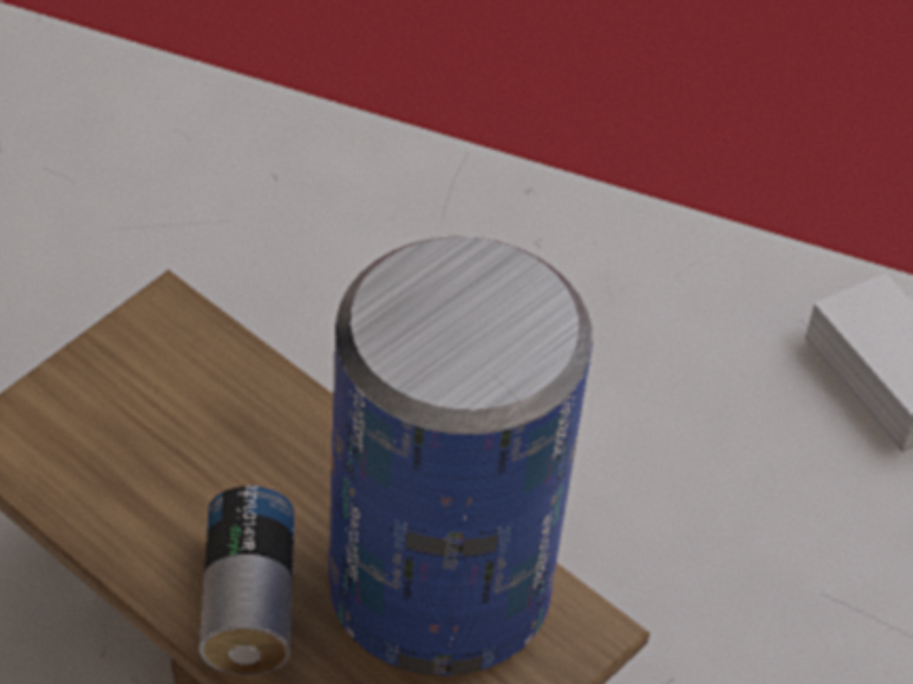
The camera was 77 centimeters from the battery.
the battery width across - 3 centimeters.
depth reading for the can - 68 centimeters.
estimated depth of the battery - 77 centimeters.
